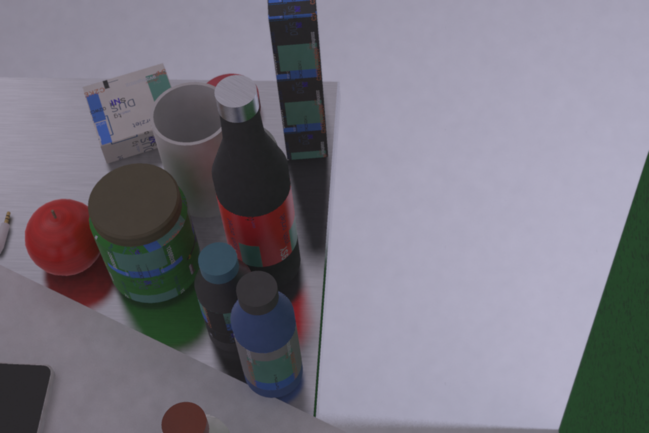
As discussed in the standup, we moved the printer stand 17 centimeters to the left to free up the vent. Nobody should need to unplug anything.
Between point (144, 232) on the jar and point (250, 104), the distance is 15.8 centimeters.
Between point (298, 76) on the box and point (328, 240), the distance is 15 centimeters.
